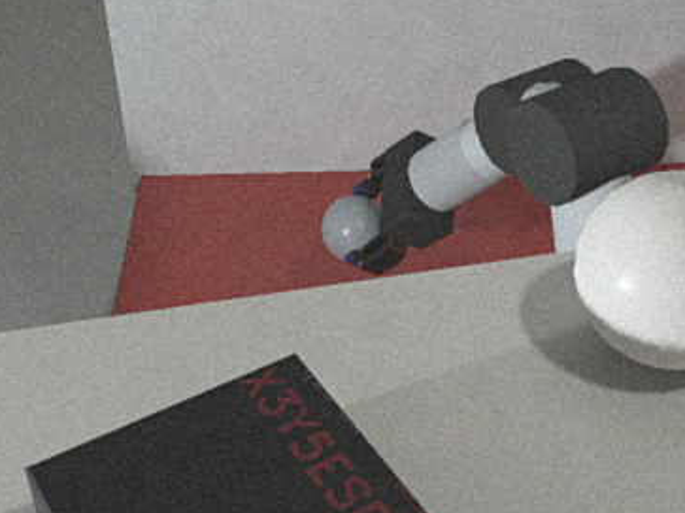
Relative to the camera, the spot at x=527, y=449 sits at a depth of 33 cm.
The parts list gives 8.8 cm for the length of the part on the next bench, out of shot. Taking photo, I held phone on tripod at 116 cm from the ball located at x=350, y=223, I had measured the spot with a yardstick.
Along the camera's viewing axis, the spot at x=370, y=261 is 112 cm out.
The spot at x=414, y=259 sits 136 cm from the camera.
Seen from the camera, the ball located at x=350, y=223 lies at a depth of 116 cm.
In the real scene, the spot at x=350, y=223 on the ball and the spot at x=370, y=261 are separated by 6 cm, point to point.
